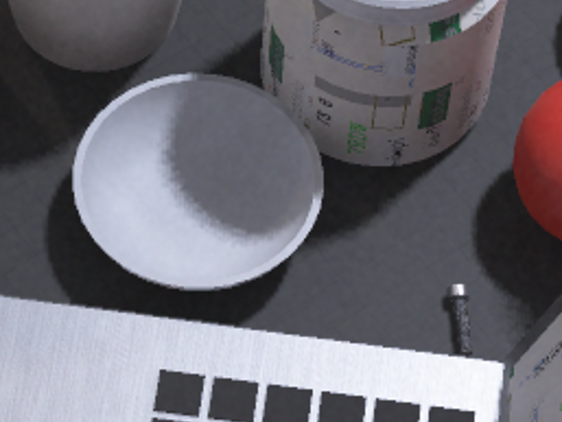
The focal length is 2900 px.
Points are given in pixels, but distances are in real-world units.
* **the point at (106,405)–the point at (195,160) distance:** 110mm
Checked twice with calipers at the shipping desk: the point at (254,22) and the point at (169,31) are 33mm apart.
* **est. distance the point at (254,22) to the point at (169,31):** 33mm
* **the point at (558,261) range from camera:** 1050mm
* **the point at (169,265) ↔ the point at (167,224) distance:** 18mm
